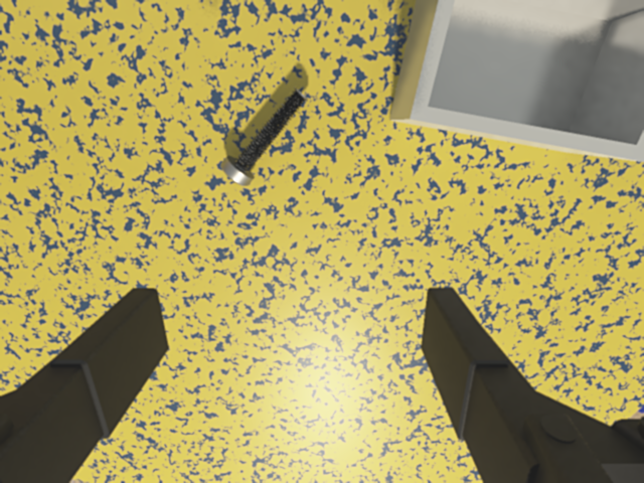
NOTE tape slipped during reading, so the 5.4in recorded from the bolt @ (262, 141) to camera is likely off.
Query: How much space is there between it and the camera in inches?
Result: Somewhere near 7.2in.
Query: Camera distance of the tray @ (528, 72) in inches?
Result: Depth: 7in.
